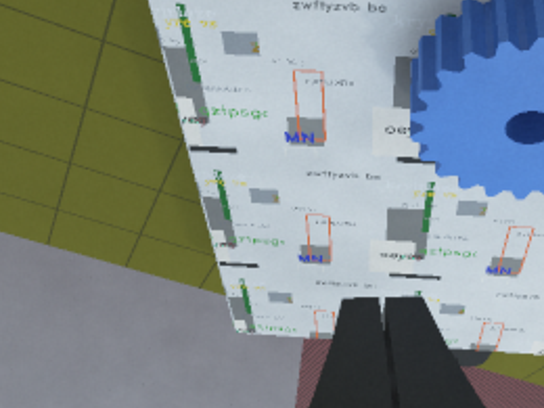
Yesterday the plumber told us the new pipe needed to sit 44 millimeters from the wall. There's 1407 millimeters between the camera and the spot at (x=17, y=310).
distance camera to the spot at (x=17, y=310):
1407 millimeters
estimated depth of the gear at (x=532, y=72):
145 millimeters
